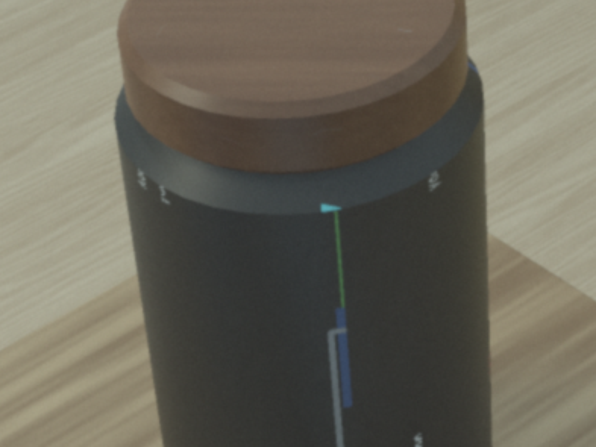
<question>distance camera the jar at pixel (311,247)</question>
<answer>38.2cm</answer>
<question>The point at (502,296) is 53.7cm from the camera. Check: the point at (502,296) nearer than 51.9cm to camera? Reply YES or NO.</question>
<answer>NO</answer>
